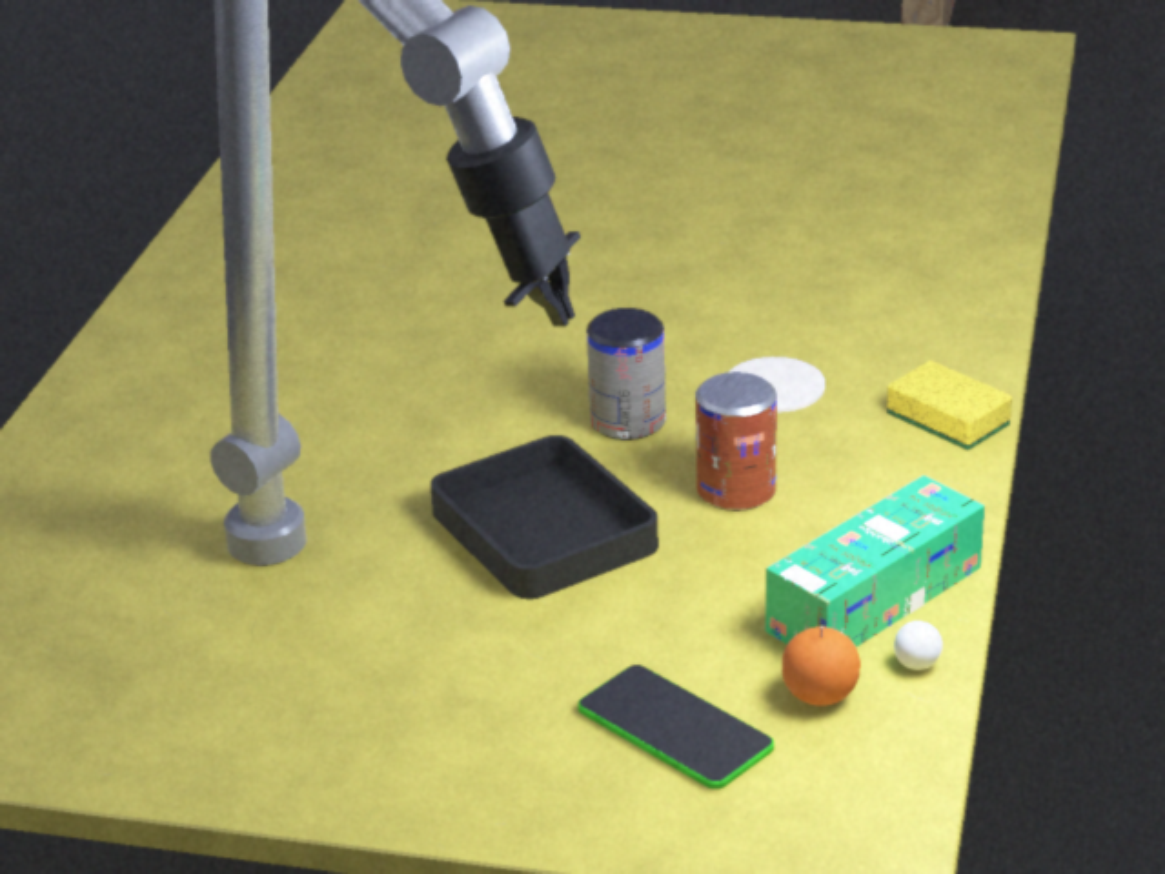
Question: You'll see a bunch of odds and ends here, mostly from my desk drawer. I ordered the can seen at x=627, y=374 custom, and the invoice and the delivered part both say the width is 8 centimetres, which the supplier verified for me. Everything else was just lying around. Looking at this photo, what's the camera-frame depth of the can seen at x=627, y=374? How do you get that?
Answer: Real span ≈ 8.0 cm (as stated)
Opposite edges: (587, 375), (664, 373)
Apparent span = √((664 - 587)² + (375 - 373)²) = 77 px
Focal length ≈ 2440 px
Distance from the camera = focal length × real span / apparent span = 2440 × 8.0 / 77 = 253.5 cm
